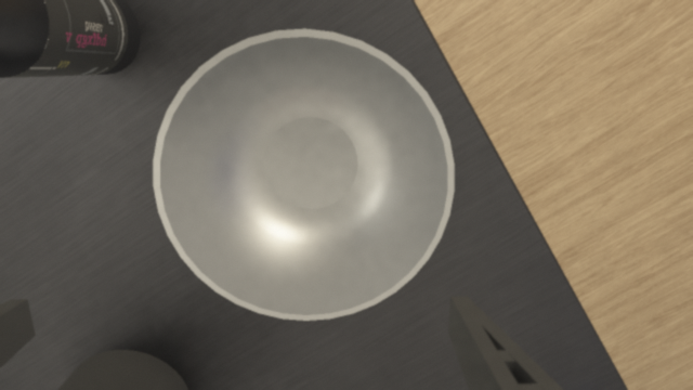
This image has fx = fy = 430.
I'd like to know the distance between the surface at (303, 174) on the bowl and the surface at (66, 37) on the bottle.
0.126 m
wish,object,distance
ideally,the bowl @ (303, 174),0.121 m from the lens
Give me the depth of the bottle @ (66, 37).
0.165 m
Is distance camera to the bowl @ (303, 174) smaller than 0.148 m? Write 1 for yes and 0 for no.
0
